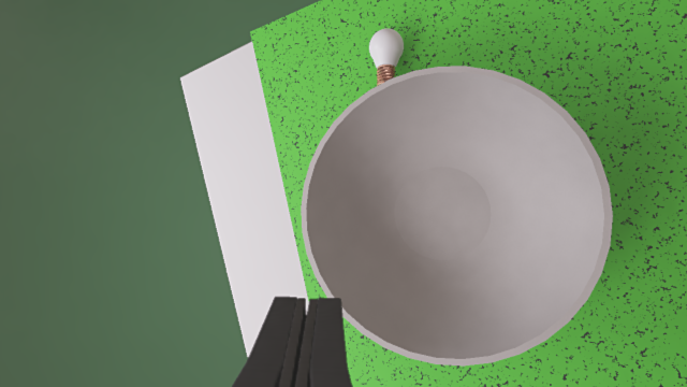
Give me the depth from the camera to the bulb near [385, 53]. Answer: 9in
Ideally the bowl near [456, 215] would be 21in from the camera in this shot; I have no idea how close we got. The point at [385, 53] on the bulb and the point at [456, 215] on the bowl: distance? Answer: 4in
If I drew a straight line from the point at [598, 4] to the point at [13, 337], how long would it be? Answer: 71in
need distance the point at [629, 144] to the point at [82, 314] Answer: 58in
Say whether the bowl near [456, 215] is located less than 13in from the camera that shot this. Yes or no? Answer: Yes
